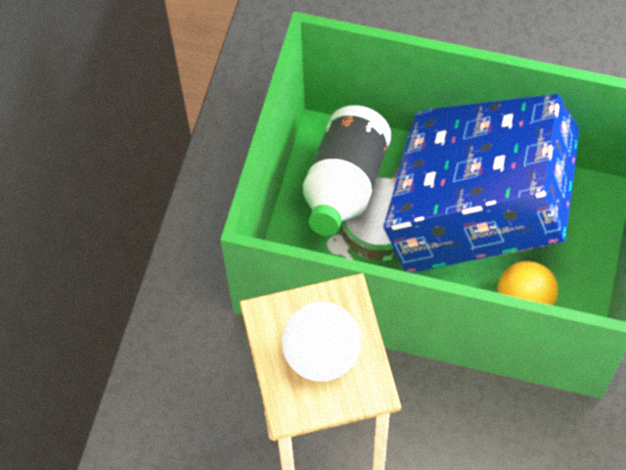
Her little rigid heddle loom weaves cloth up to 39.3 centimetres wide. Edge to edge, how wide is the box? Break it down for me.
Distance ~ 135.4 cm
Edge pixels: (392, 194), (574, 171)
Size in pixels = sqrt((574 - 392)**2 + (194 - 171)**2) = 183 px
Focal length ~ 1390 px
True size = distance * size in pixels / focal length = 135.4 * 183 / 1390 = 17.8 cm
